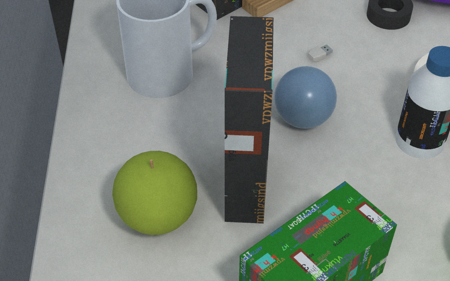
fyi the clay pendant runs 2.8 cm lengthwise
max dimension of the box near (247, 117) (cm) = 19.9
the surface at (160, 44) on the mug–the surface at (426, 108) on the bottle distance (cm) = 28
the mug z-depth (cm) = 76
